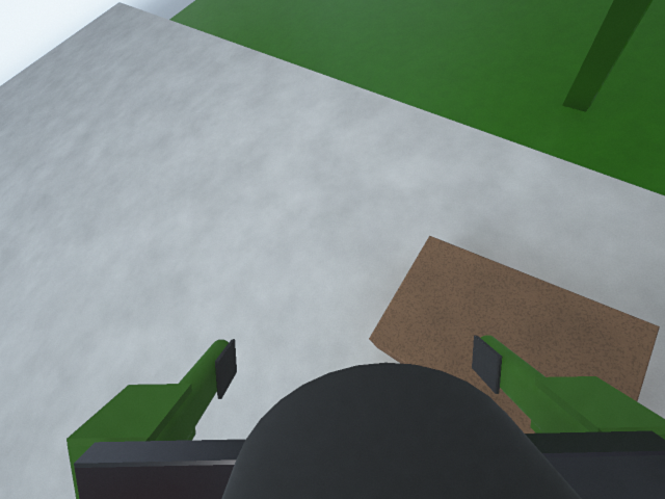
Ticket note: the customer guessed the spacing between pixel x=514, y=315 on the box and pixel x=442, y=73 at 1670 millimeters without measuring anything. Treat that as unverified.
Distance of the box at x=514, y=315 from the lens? 154 millimeters
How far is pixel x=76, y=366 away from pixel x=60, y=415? 42 millimeters
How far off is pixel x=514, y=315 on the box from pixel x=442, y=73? 1787 millimeters
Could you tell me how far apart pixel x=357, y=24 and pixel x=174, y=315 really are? 2483 millimeters
